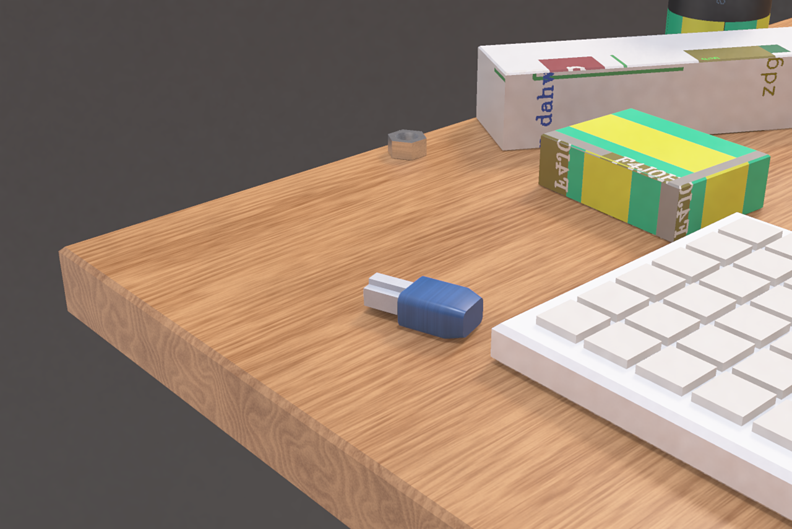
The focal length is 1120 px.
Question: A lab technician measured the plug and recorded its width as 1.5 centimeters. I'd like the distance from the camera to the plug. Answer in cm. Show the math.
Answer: True span = 1.5 cm (your figure)
Edges: (415, 330), (429, 277)
Apparent span = √((429 - 415)² + (330 - 277)²) = 55 px
Distance = focal length × true span / apparent span = 1120 × 1.5 / 55 = 30.5 cm
